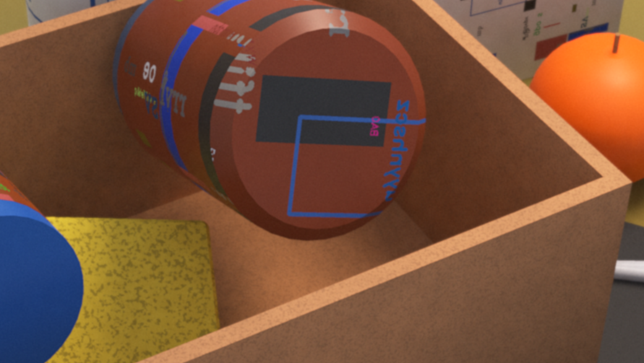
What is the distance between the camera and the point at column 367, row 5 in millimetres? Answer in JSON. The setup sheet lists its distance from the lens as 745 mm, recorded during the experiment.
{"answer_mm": 745}
